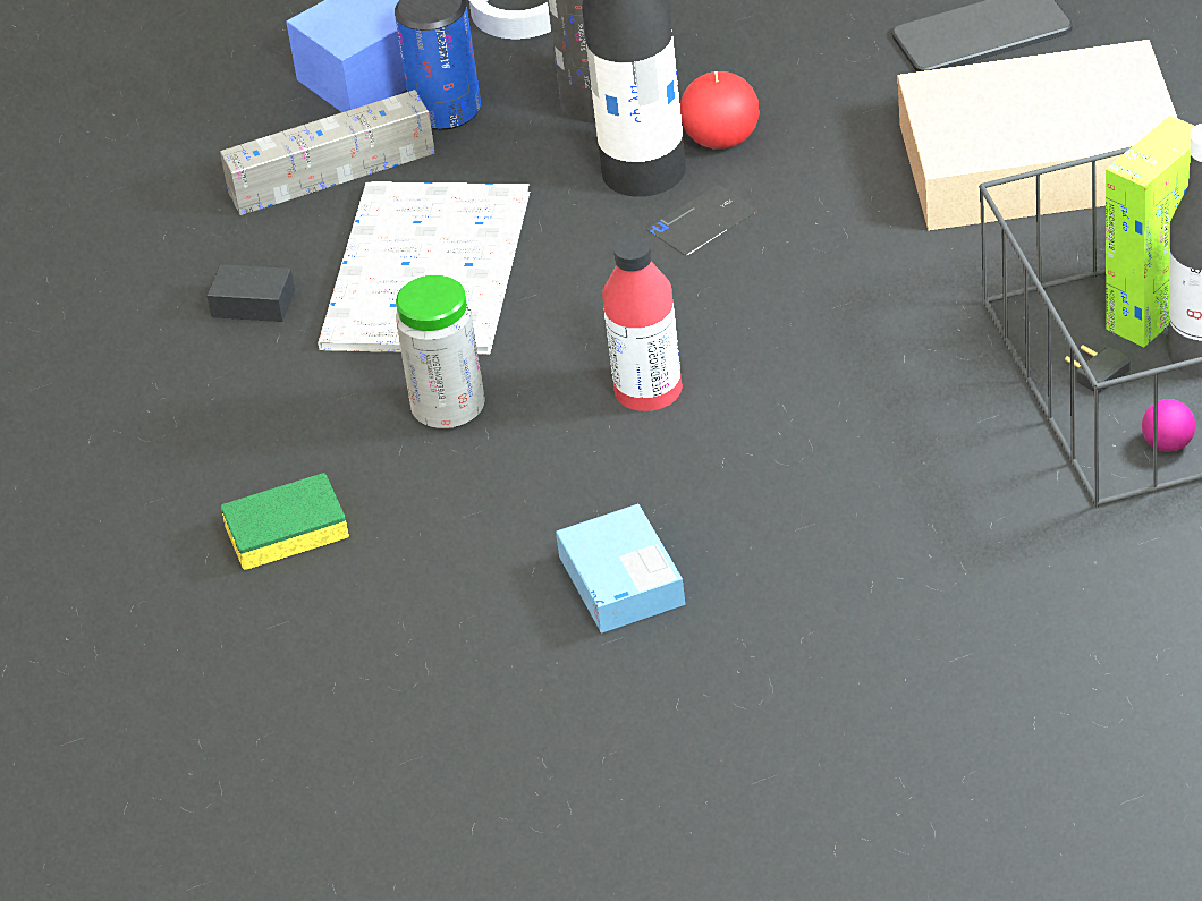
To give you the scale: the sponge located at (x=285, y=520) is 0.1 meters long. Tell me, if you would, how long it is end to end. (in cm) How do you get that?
Real span: about 10.0 cm (from the question)
No estimate is needed, so the answer is 10.0 cm.
